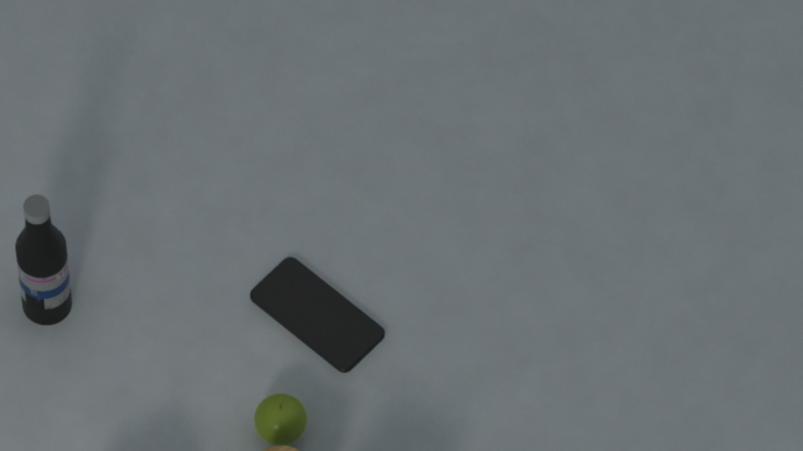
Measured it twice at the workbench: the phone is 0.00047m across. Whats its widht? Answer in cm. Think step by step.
0.00047m can't be right, so I'll go by the picture.
Depth ≈ 501.2 cm
Edge pixels: (298, 338), (336, 290)
Size in the image = sqrt((336 - 298)^2 + (338 - 290)^2) = 61 px
Focal length ≈ 4200 px
Physical size = depth * size in the image / focal length = 501.2 * 61 / 4200 = 7.3 cm
